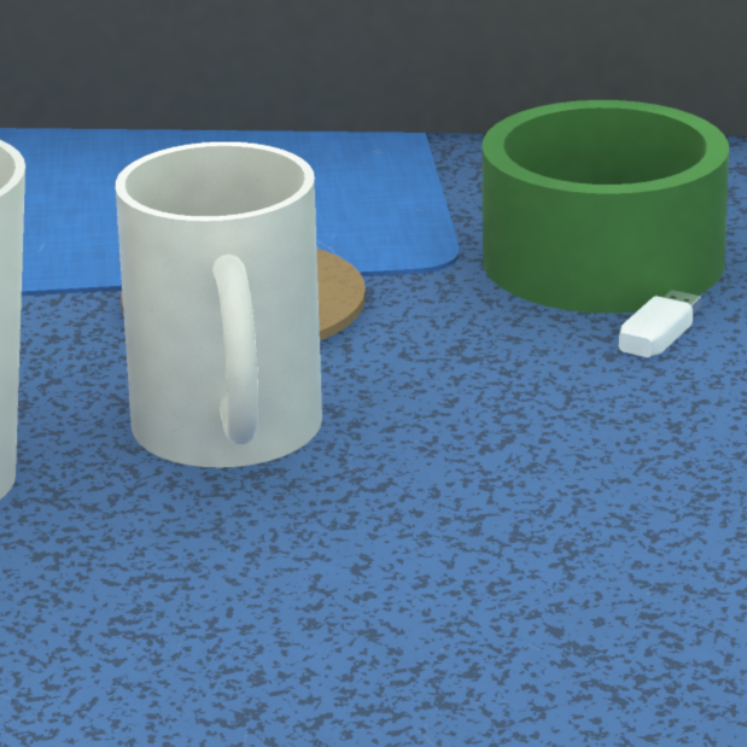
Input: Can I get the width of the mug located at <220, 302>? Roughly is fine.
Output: around 0.06 meters
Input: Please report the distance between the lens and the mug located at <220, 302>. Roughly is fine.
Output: around 0.82 meters
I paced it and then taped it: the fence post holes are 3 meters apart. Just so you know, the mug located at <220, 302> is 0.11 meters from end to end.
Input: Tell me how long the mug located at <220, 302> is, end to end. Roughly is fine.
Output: 0.11 meters
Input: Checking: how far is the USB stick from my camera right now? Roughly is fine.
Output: around 0.93 meters
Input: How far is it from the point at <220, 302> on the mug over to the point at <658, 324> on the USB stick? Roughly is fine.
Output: around 0.19 meters
